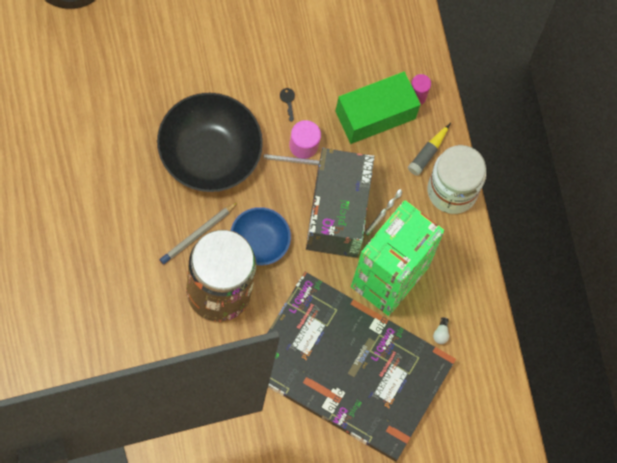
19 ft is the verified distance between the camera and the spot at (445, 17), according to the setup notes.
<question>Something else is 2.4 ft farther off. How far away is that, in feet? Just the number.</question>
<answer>21.4</answer>
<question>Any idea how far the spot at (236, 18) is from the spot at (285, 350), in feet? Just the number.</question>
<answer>2.2</answer>
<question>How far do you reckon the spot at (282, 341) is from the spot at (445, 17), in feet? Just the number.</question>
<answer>5.8</answer>
